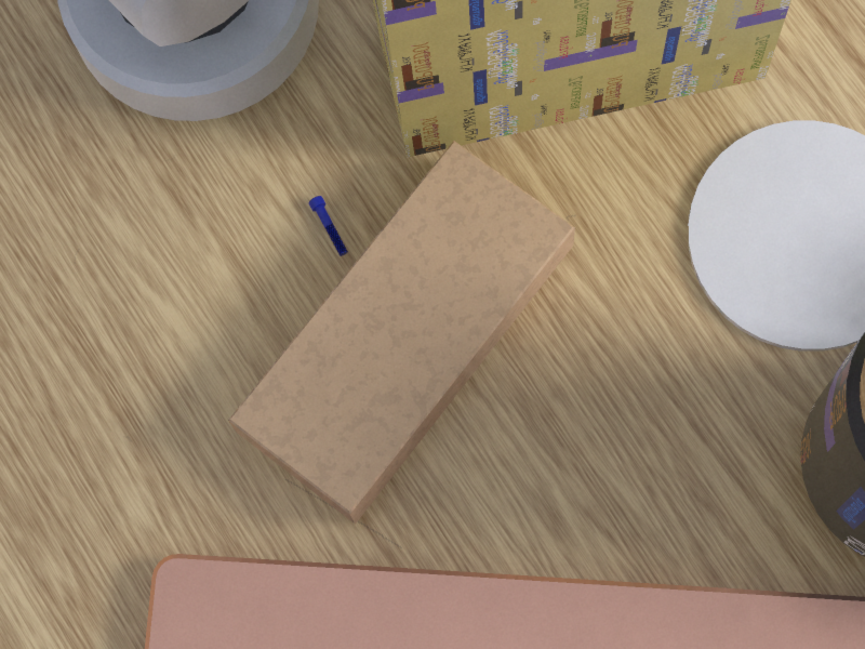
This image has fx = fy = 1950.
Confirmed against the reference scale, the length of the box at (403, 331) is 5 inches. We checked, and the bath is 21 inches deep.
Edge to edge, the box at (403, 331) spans 2 inches.
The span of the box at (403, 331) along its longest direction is 5 inches.
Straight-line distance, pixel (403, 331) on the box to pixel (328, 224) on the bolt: 2 inches.
